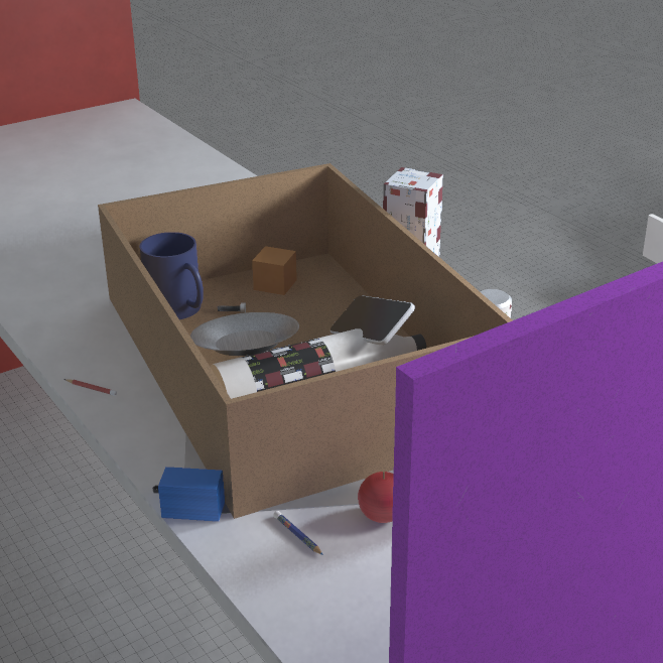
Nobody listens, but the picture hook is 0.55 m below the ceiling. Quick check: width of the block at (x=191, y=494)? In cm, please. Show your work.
Depth ≈ 131.9 cm
Opposite edges: (159, 492), (224, 496)
Apparent span = √((224 - 159)² + (496 - 492)²) = 65 px
Focal length ≈ 1100 px
Real span = depth · apparent span / focal length = 131.9 · 65 / 1100 = 7.8 cm
